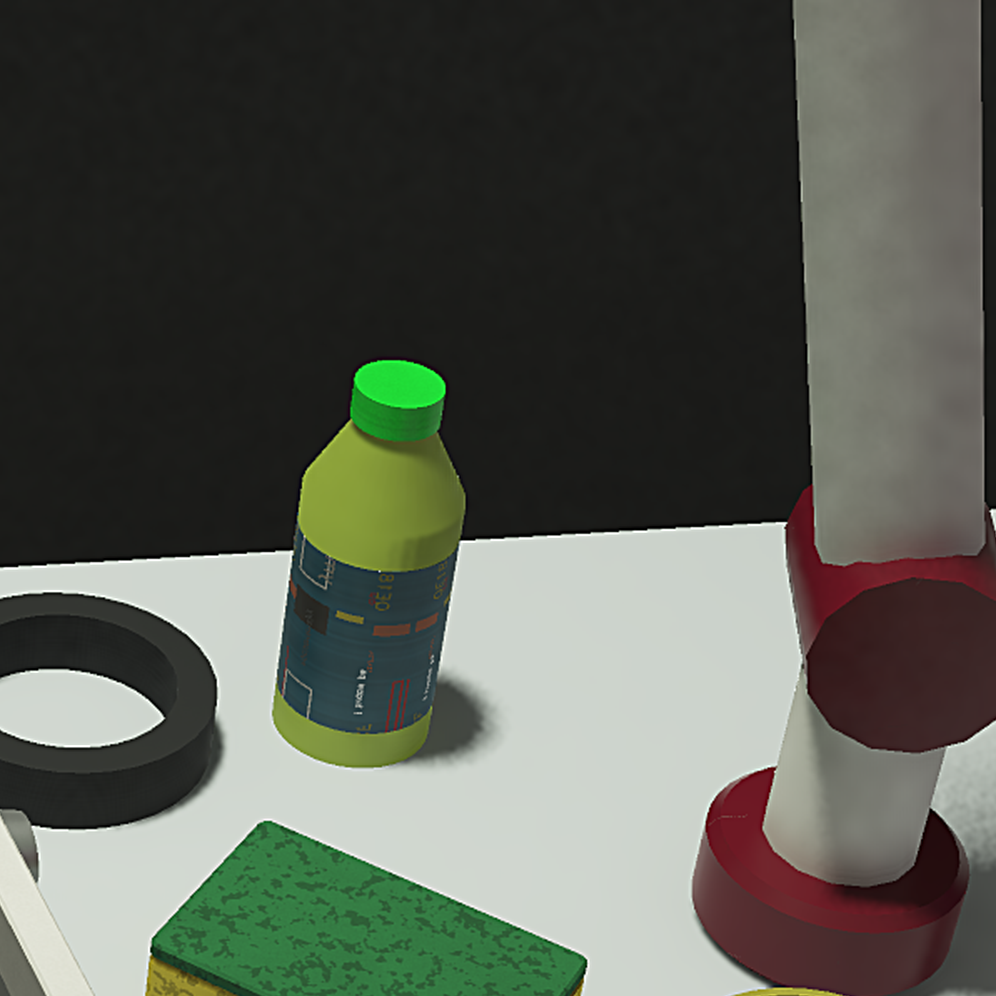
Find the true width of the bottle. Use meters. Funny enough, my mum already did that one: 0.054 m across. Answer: The width of the bottle is 0.054 m.
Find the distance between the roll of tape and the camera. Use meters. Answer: Seen from the camera, the roll of tape lies at a depth of 1.141 m.
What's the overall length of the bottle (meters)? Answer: The span of the bottle along its longest direction is 0.146 m.
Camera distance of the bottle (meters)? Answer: The camera depth at the bottle is 1.069 m.
